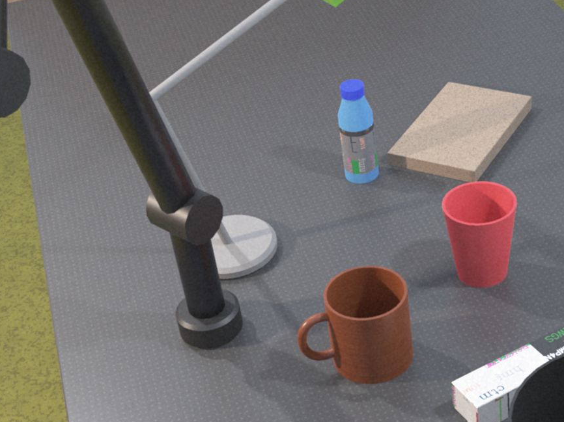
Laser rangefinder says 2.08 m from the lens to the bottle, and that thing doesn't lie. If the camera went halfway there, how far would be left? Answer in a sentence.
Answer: Going by the figure you gave, it's 1.04 m.
